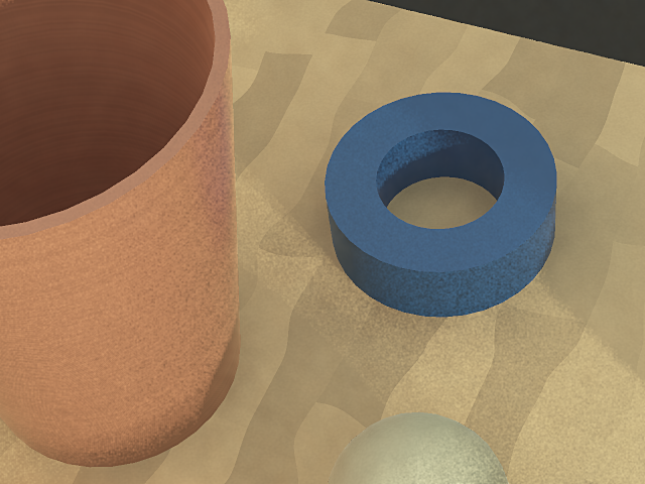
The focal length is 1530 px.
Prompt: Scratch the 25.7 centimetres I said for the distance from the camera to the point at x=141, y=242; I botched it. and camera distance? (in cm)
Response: 29 centimetres

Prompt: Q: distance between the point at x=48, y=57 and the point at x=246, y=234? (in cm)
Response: 7.8 centimetres

